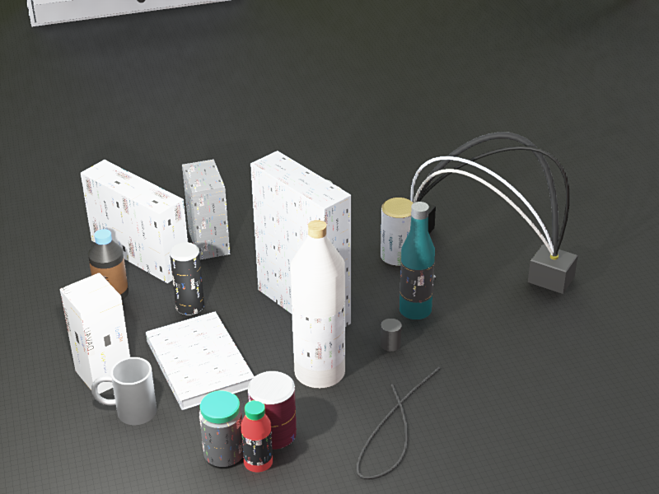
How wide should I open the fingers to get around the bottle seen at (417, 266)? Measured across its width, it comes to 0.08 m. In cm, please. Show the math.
Real span = 8.0 cm (your figure)
Answer: 8.0 cm
